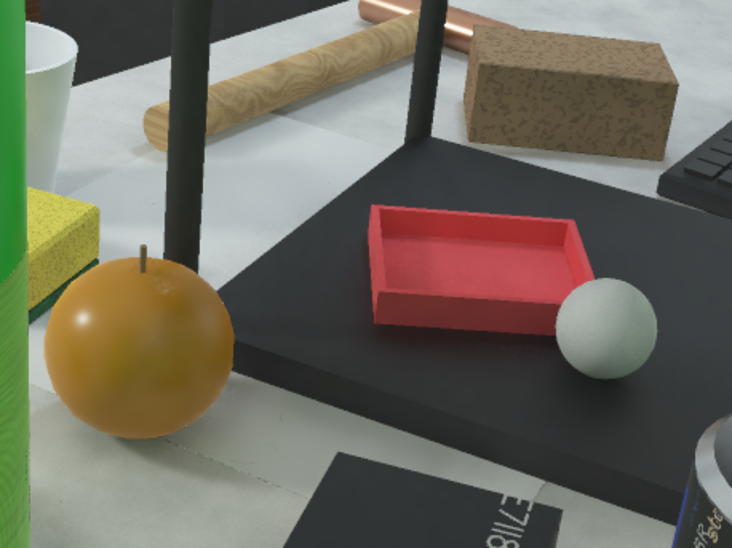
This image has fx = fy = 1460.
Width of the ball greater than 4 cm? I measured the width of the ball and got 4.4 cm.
Yes.

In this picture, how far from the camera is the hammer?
Depth: 97.6 cm.

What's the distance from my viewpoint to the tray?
74.7 cm from the camera.

